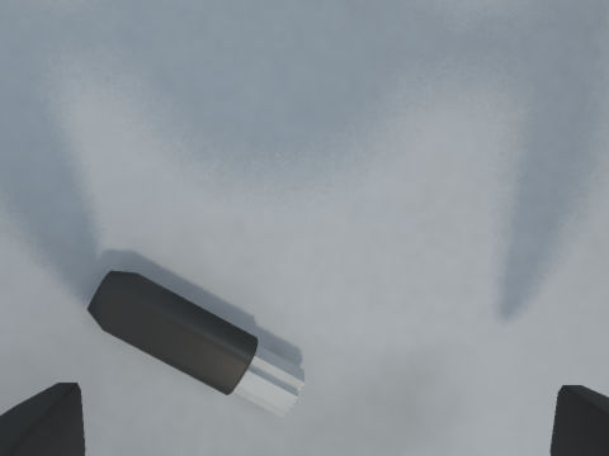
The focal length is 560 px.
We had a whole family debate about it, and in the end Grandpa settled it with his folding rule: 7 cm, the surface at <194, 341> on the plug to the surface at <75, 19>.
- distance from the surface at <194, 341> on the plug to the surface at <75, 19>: 7 cm.
